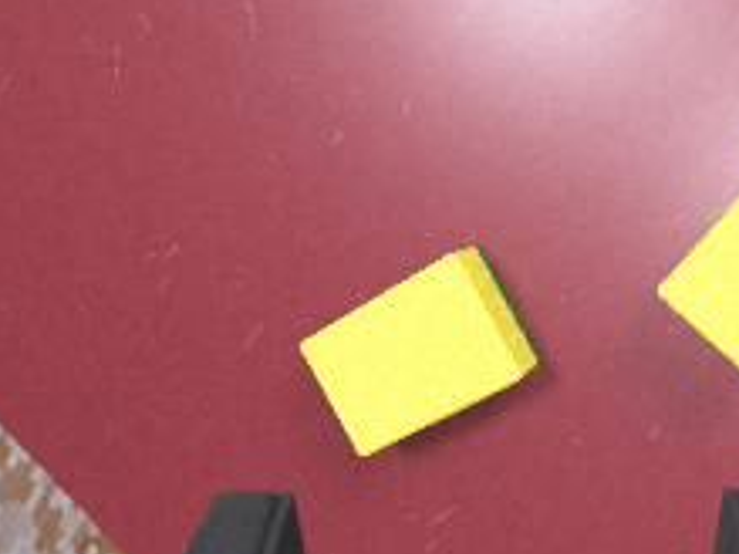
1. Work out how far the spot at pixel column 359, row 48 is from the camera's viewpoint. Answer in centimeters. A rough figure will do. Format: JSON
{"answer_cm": 42}
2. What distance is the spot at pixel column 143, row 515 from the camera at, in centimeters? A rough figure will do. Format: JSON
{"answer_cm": 55}
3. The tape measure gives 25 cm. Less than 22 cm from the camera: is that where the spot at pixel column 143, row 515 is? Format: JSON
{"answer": false}
